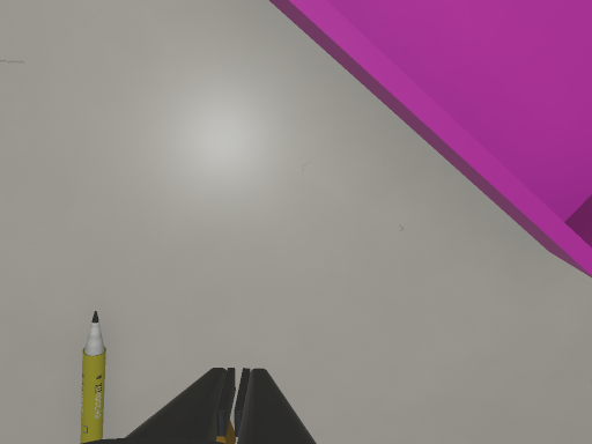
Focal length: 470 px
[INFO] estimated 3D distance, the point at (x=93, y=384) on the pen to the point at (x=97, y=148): 11cm.
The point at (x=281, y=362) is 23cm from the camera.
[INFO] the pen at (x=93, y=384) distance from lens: 21cm.
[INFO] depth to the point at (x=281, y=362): 23cm.
